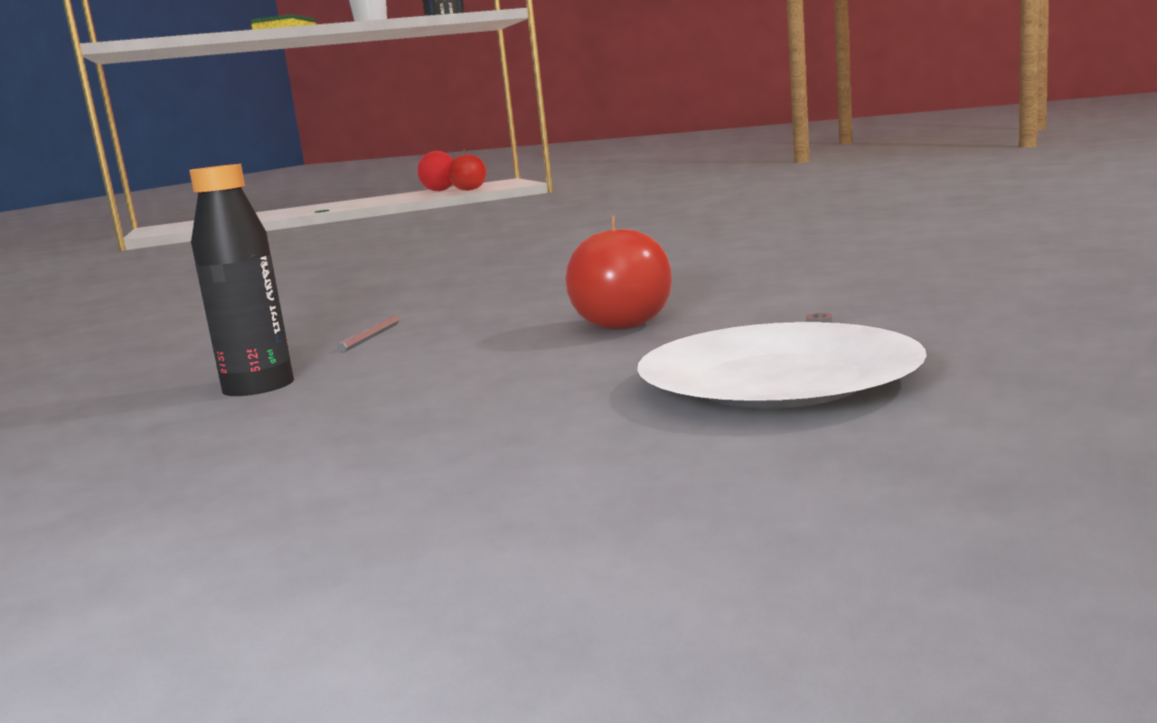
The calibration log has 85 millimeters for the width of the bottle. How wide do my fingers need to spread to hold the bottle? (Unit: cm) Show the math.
Physical span ≈ 8.5 cm (from the question)
So the width is 8.5 cm.
